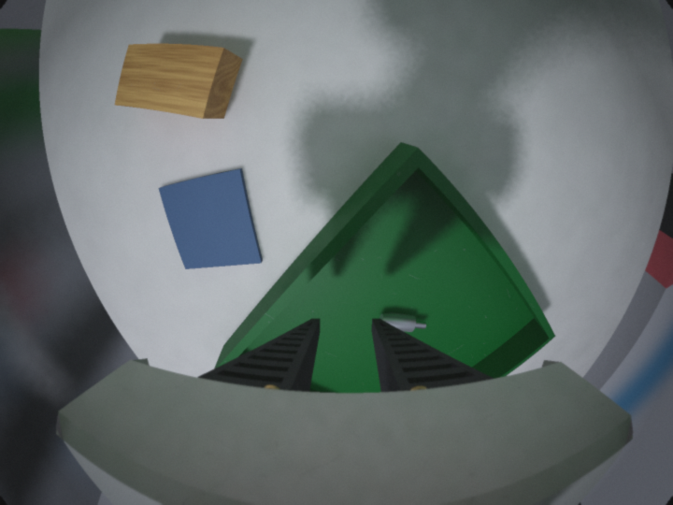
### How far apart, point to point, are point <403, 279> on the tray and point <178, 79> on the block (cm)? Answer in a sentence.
From point <403, 279> on the tray to point <178, 79> on the block it is 17 cm.

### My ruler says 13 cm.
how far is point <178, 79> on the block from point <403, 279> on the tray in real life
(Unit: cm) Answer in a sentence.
Taking depth into account, point <403, 279> on the tray and point <178, 79> on the block are 13 cm apart.

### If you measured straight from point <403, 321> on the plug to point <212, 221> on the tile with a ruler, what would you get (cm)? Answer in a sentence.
A straight line from point <403, 321> on the plug to point <212, 221> on the tile would be 11 cm long.

